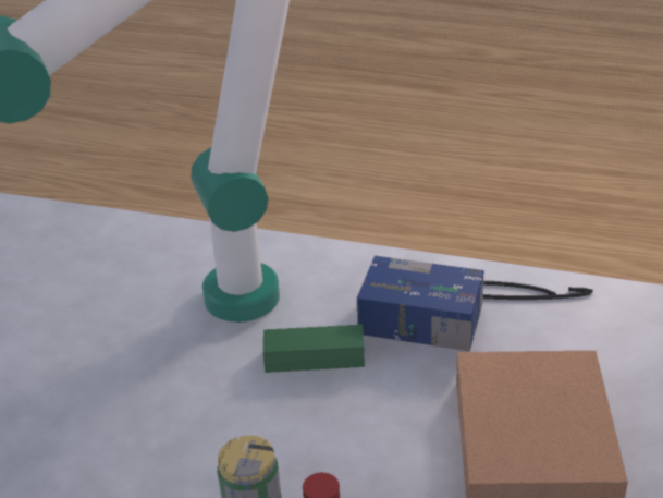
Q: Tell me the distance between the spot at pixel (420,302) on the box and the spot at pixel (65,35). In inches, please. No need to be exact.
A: 23 inches
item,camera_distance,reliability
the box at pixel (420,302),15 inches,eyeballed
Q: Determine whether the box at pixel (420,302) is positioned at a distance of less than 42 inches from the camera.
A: no
